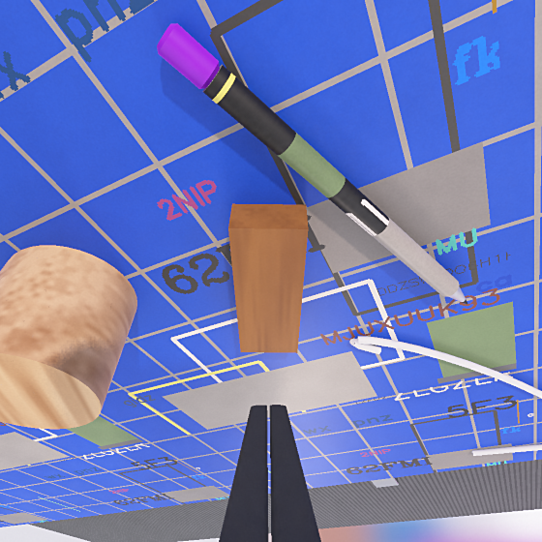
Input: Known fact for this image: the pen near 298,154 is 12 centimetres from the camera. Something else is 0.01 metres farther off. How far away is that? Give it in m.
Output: 0.13 metres
